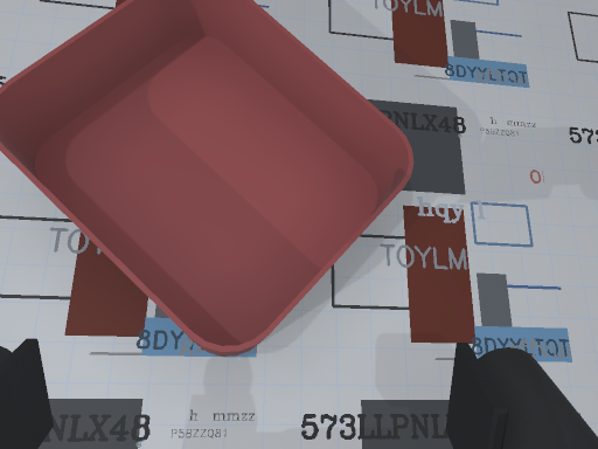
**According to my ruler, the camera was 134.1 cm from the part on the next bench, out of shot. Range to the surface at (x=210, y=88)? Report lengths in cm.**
25.7

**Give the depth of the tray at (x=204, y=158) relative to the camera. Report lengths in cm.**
24.5

